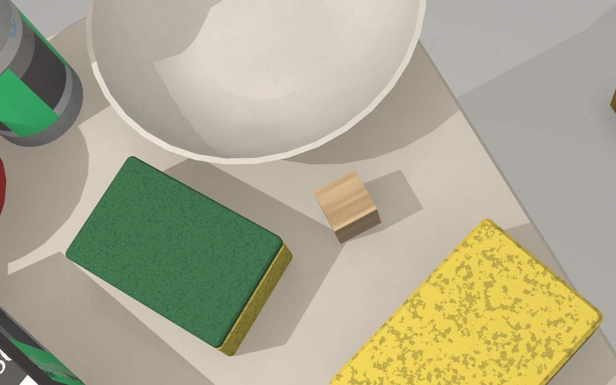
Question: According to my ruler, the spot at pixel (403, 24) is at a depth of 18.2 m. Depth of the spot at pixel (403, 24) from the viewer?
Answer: About 18.2 inches, going by the photo. Is 18.2 m a typo?

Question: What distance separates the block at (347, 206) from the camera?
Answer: About 17.4 inches

